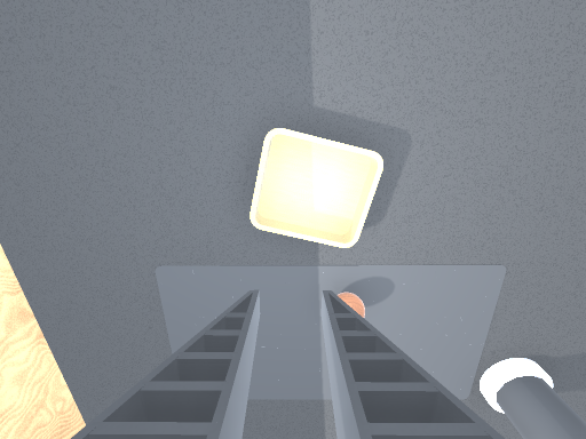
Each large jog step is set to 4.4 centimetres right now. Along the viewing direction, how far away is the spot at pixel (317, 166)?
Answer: 28.4 centimetres
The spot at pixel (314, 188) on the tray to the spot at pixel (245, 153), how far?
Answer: 8.5 centimetres
